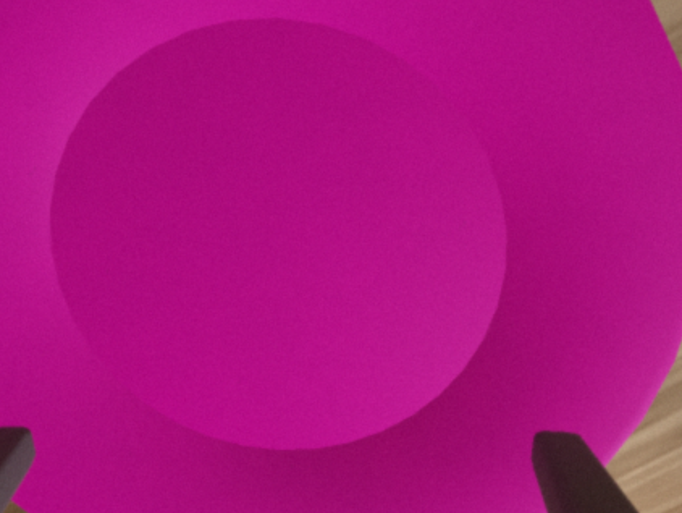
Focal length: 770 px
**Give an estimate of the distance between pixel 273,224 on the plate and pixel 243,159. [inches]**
roughly 0.7 inches

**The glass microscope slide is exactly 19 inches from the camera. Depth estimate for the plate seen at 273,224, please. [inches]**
roughly 7.2 inches

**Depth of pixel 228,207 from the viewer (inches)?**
roughly 7.2 inches

